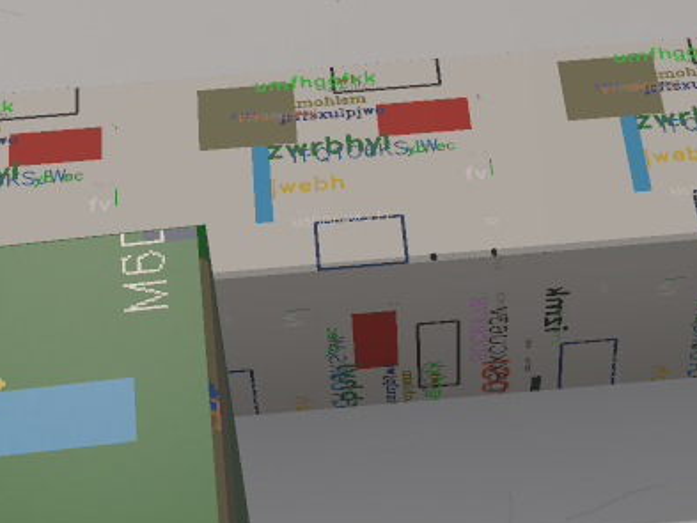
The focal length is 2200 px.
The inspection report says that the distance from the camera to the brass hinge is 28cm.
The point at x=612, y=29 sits 44.2cm from the camera.
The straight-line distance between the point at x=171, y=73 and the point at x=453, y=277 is 10.4cm.
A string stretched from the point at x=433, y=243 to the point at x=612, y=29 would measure 10.3cm.
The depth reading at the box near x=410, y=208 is 36.2cm.
